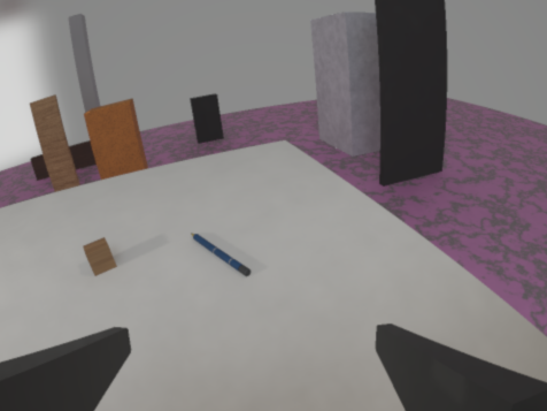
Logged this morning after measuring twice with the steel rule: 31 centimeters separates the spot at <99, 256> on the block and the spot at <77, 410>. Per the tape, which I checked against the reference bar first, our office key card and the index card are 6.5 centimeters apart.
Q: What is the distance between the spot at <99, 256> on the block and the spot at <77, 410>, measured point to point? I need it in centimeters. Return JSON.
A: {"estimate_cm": 31}
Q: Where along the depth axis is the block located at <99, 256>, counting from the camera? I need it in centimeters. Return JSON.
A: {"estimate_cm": 33.6}
